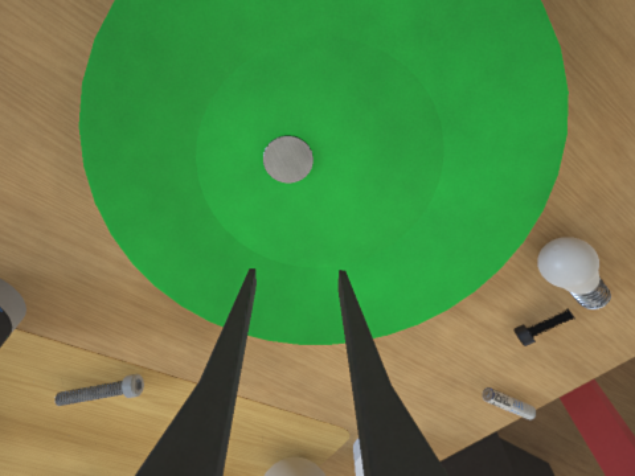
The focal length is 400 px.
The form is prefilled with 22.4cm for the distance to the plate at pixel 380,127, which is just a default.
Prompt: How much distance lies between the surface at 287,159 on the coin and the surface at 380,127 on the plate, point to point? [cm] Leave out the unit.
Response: 4.5

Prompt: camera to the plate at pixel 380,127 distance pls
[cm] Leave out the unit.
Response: 18.5

